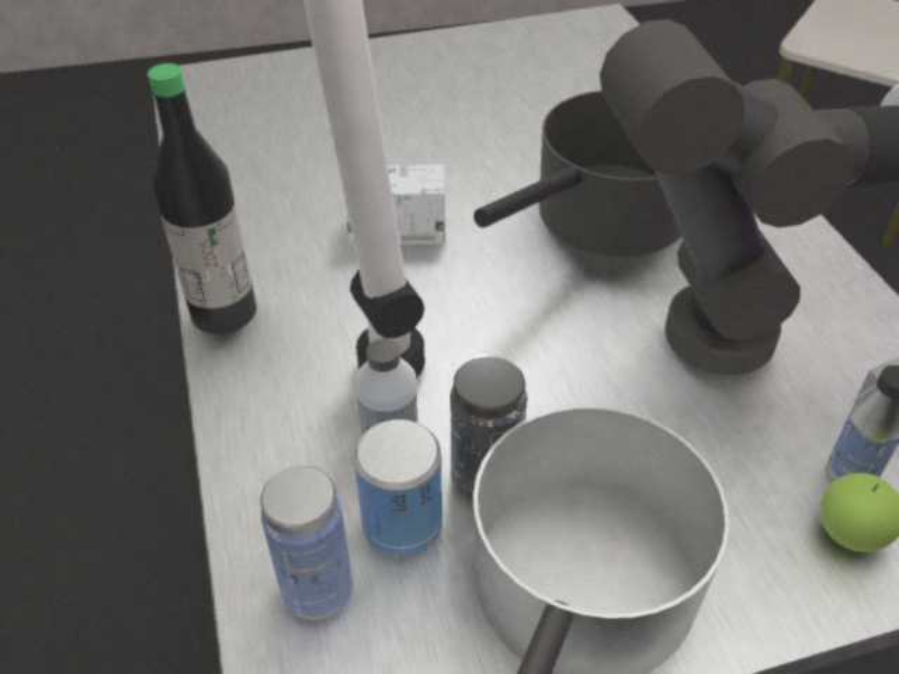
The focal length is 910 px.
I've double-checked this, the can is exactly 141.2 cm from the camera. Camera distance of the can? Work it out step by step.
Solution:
Distance from the camera ≈ 141.2 cm (as stated)
So the depth is 141.2 cm.
